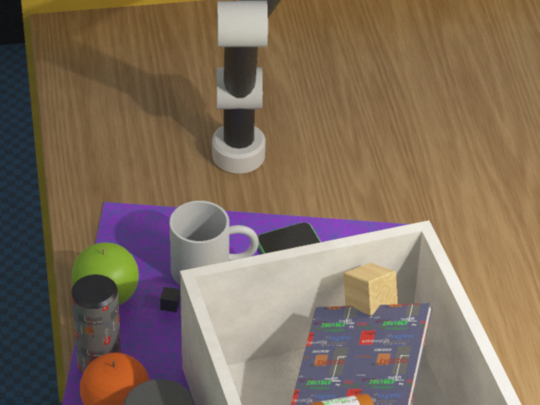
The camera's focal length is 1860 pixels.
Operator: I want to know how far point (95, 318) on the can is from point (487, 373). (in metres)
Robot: 0.45
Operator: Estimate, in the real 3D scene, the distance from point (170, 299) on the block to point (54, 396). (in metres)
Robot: 1.11
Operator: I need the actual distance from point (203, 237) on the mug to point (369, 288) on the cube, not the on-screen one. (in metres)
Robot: 0.32
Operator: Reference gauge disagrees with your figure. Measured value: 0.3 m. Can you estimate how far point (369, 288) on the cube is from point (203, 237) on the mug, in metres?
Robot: 0.3
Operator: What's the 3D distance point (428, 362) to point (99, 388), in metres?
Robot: 0.38
